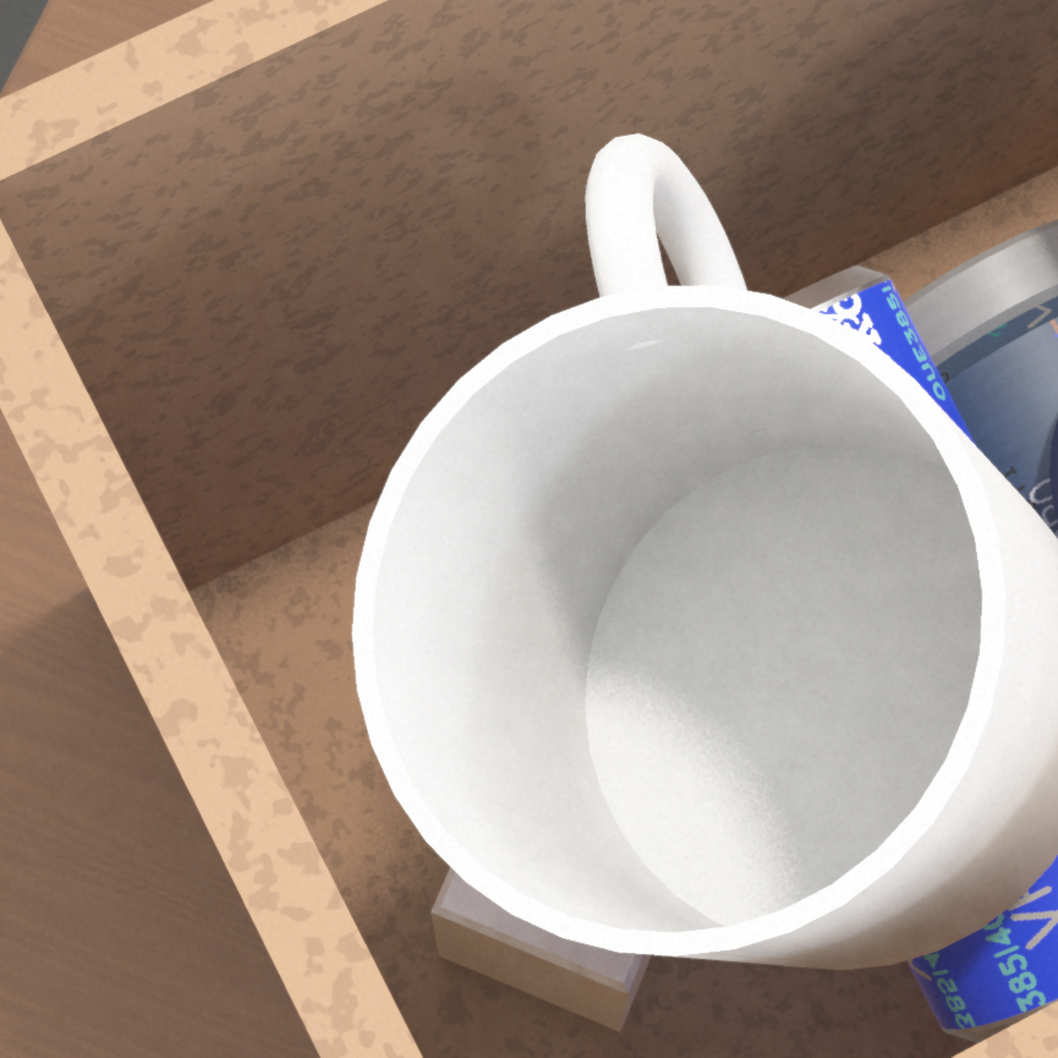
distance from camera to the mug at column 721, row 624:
0.503 m.
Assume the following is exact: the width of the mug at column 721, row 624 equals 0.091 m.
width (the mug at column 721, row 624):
0.091 m.
